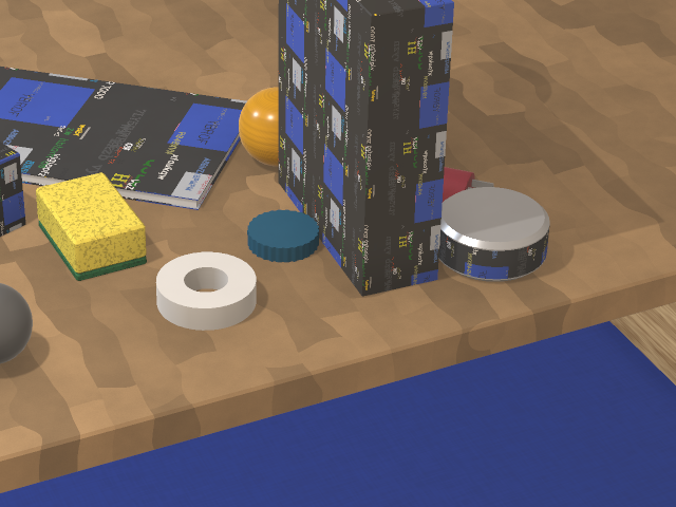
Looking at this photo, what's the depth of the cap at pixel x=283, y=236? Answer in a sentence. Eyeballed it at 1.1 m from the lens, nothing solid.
The camera is separated from the cap at pixel x=283, y=236 by 1.38 m.
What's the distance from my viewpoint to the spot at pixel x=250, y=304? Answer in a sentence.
Along the camera's viewing axis, the spot at pixel x=250, y=304 is 1.31 m out.
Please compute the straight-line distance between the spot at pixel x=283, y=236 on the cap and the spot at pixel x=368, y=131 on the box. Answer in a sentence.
The distance from the spot at pixel x=283, y=236 on the cap to the spot at pixel x=368, y=131 on the box is 0.15 m.
